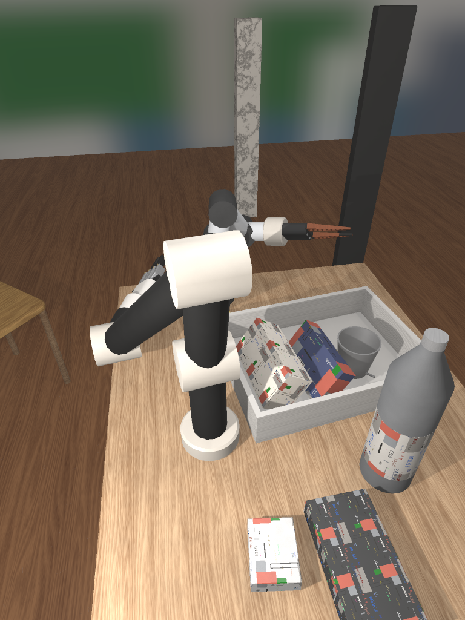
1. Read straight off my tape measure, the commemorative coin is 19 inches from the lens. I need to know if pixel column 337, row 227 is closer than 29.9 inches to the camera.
no
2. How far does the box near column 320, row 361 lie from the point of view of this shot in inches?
32.8 inches
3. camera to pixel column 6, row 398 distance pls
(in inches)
74.9 inches
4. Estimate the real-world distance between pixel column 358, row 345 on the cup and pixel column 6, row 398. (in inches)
65.8 inches
